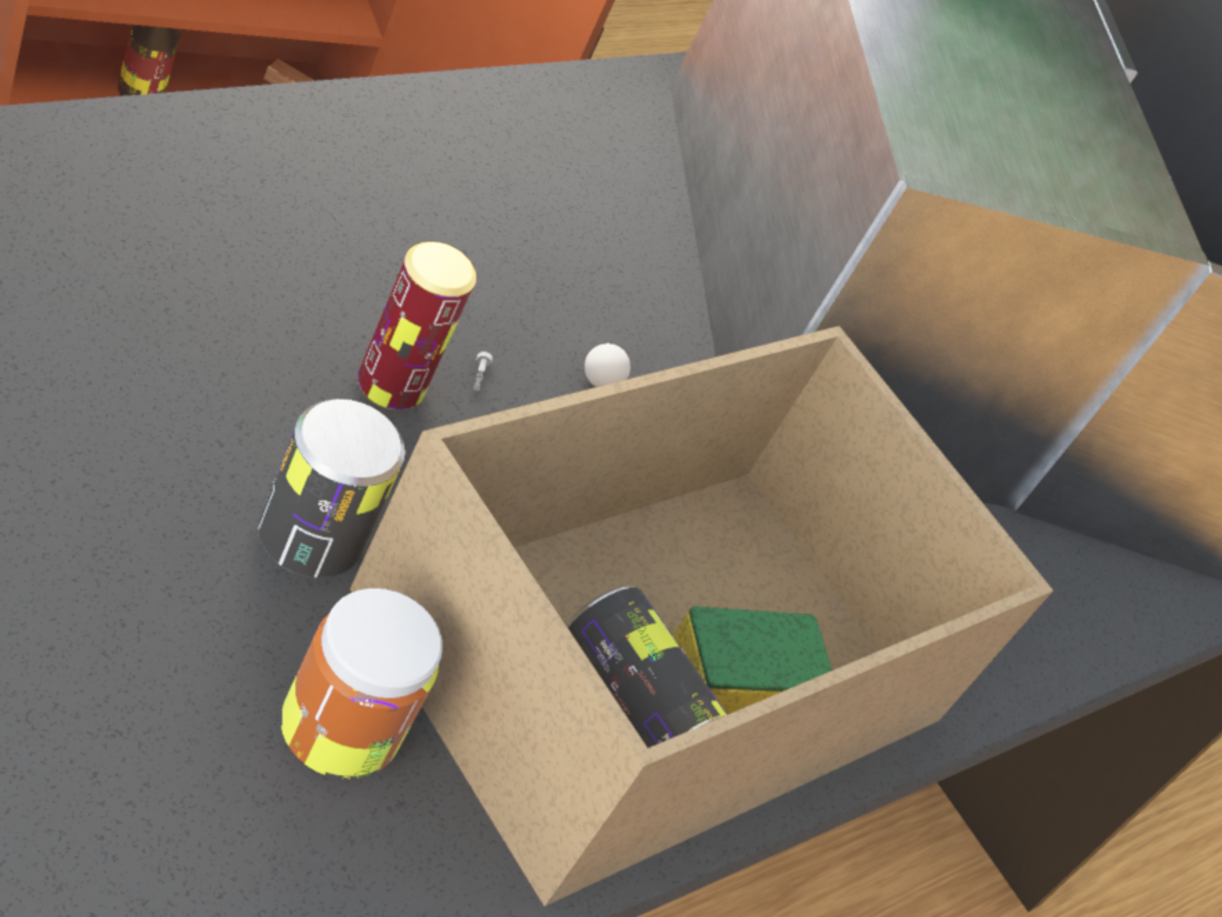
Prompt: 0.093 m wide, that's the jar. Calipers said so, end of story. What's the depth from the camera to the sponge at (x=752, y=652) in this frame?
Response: The depth is 1.657 m.

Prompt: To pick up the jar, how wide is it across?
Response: 0.093 m

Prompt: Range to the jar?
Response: Depth: 1.383 m.

